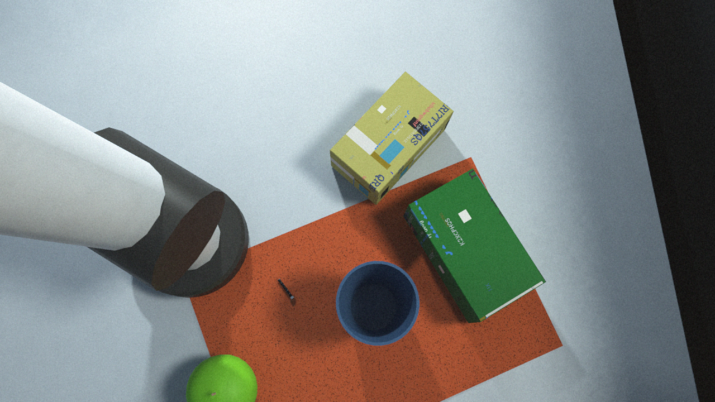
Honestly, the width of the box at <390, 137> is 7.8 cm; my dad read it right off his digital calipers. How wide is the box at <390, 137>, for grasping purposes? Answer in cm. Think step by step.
Actual size = 7.8 cm, as given
There's nothing to calculate: the width is 7.8 cm.
